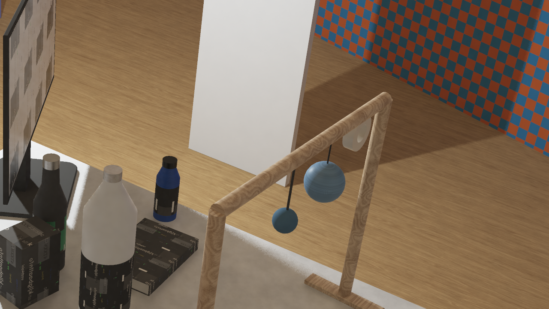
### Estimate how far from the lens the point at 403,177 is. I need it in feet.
12.3

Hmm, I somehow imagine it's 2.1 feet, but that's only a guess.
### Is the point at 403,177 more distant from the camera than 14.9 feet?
no

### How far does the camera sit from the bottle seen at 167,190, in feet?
6.5

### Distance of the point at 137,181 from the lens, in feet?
11.4

